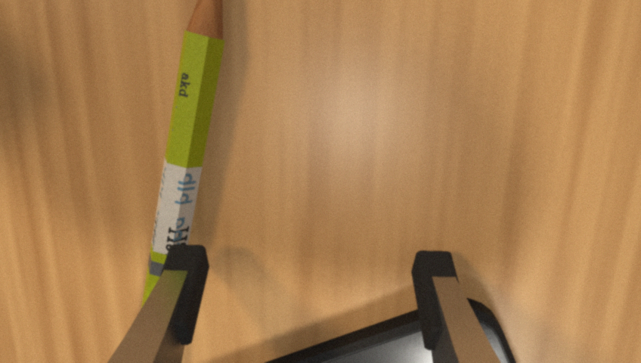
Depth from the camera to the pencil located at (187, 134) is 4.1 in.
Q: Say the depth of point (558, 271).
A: 4.5 in
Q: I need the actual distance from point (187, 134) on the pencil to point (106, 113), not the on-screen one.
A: 1 in
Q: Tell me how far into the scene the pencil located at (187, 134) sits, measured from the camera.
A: 4.1 in
